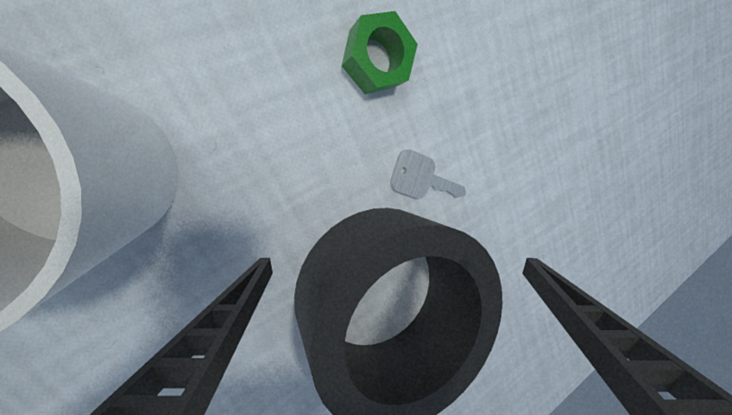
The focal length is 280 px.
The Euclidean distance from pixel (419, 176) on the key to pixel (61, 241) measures 152 mm.
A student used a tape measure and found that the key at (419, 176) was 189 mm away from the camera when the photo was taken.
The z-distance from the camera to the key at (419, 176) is 189 mm.
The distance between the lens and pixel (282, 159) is 158 mm.
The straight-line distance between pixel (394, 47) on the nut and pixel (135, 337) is 210 mm.
